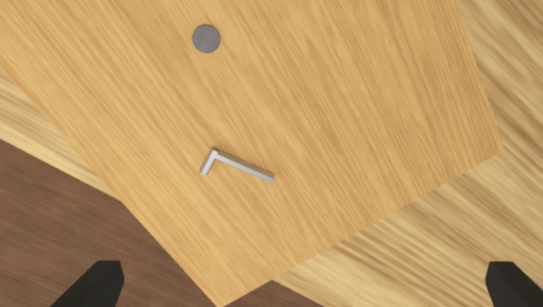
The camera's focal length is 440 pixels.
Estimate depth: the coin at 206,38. About 33.1cm from the camera.
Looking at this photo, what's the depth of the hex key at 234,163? 36.8cm, roughly.
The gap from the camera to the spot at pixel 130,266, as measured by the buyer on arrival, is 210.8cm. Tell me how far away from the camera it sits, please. It's 210.8cm away.
